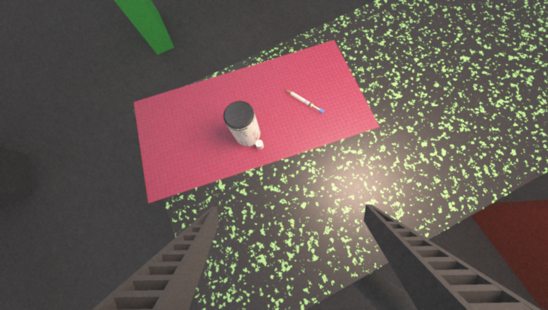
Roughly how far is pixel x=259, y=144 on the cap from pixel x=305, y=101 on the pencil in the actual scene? Approximately 0.175 m
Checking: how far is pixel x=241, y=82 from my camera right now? Approximately 0.593 m
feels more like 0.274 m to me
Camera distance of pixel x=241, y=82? Approximately 0.593 m
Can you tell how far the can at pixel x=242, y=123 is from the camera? Approximately 0.423 m
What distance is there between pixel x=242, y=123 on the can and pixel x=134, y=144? Approximately 1.434 m
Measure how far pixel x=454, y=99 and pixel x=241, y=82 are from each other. Approximately 0.579 m
